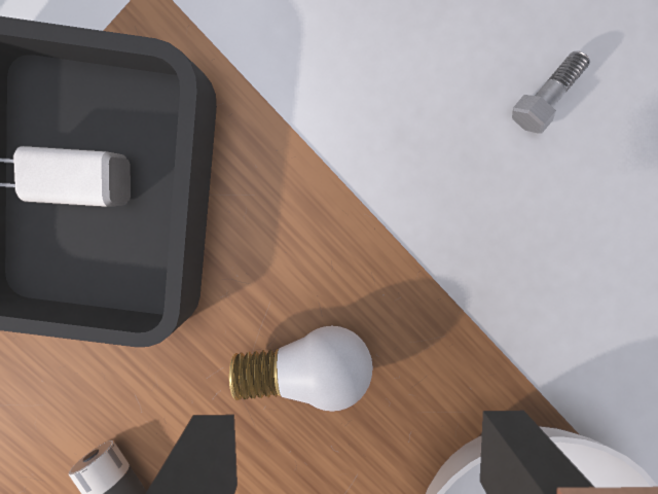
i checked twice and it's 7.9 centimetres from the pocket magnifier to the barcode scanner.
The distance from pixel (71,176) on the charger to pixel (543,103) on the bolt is 24.3 centimetres.
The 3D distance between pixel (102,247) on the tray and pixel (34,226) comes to 4 centimetres.
